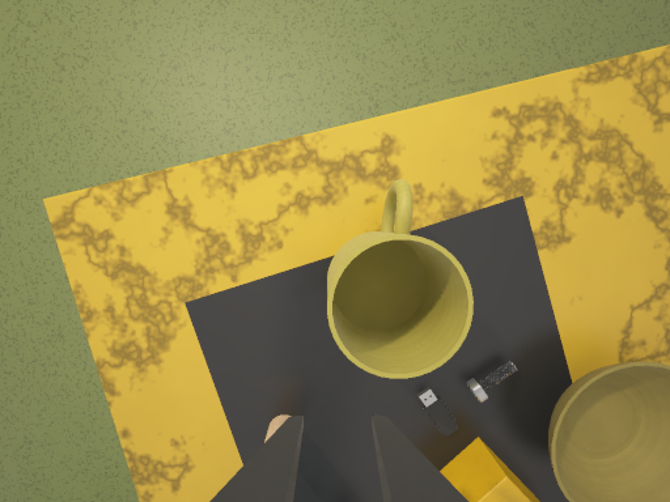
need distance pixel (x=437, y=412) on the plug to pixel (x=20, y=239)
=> 126.4 cm
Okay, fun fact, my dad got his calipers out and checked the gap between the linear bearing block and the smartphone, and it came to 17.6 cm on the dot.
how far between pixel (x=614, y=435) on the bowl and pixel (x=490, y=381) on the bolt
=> 13.1 cm
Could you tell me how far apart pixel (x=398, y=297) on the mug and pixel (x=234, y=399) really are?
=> 16.6 cm
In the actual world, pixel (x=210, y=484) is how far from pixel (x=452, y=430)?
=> 21.8 cm
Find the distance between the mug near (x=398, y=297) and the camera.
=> 28.3 cm
